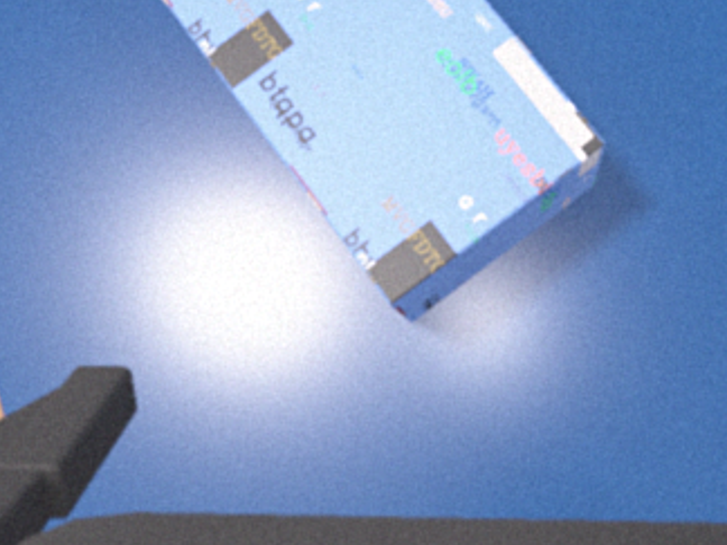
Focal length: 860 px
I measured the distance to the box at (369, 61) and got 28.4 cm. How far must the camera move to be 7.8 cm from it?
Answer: 20.6 cm
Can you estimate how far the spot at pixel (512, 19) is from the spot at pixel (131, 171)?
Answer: 16.1 cm
